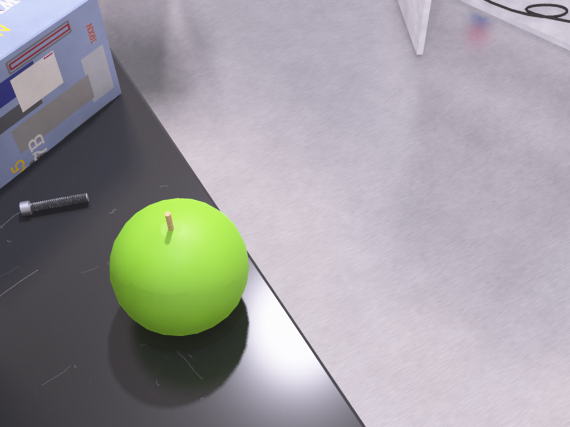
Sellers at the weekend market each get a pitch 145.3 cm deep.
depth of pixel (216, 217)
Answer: 33 cm, roughly.
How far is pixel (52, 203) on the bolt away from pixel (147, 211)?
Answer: I'd say 9.2 cm.
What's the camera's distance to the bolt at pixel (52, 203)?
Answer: About 39.6 cm.
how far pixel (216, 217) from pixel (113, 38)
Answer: approx 159 cm
